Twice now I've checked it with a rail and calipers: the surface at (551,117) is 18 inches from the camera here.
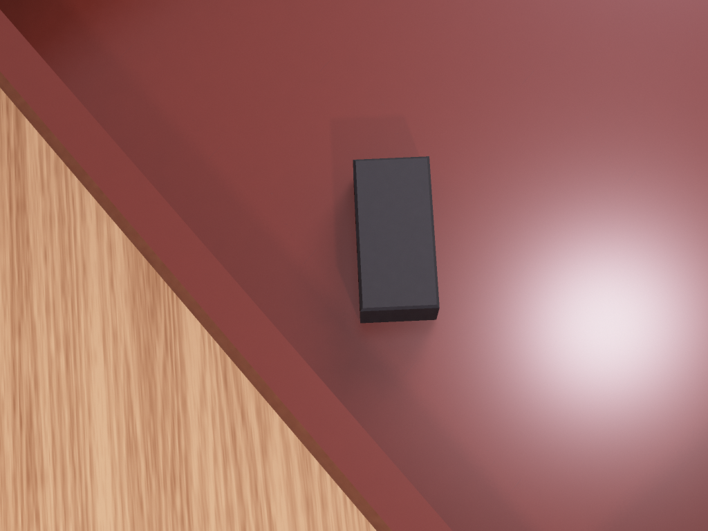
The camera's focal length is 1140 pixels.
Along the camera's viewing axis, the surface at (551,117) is 18 inches out.
